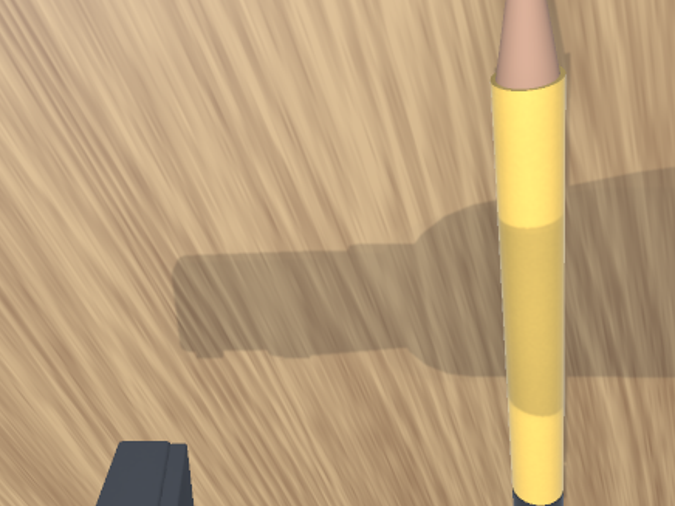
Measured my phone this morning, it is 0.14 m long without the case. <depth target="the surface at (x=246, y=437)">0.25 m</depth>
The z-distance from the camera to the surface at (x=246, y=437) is 0.25 m.
